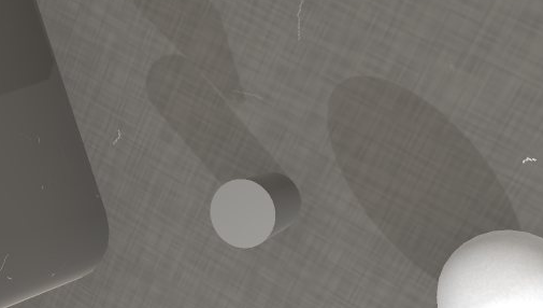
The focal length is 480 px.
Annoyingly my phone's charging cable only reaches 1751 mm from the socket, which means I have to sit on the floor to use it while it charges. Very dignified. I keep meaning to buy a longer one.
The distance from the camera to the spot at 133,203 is 199 mm.
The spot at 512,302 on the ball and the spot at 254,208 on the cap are 78 mm apart.
